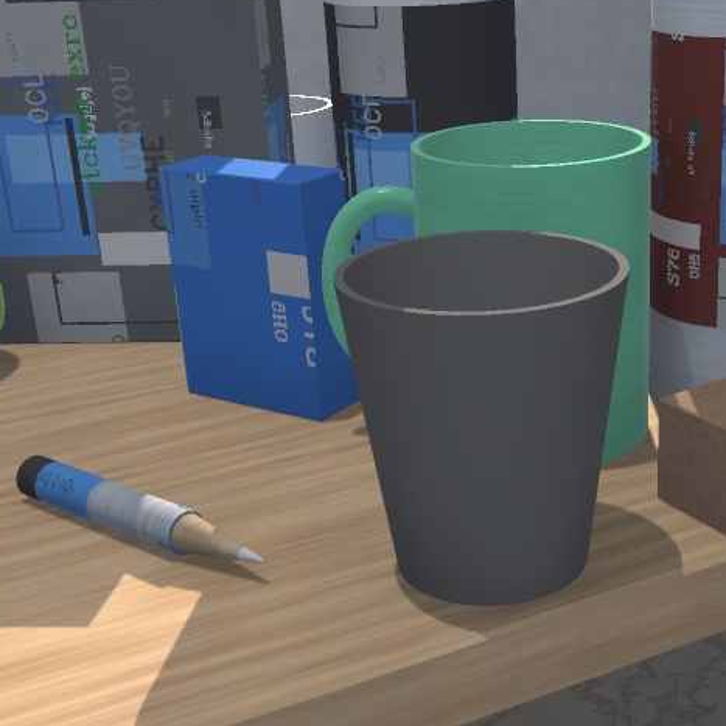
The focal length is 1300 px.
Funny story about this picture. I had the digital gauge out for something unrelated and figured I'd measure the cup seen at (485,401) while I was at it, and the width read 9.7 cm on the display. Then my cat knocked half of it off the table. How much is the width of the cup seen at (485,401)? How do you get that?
True size: about 9.7 cm (as stated)
Answer: 9.7 cm
